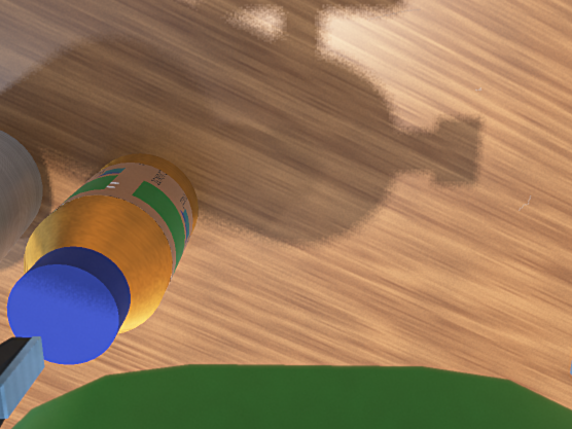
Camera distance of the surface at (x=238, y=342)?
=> 293 millimeters.
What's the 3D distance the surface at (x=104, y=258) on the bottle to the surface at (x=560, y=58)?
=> 181 millimeters.
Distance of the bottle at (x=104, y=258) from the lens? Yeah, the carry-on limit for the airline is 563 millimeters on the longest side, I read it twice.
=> 191 millimeters.
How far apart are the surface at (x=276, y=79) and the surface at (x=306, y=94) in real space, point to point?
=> 13 millimeters.
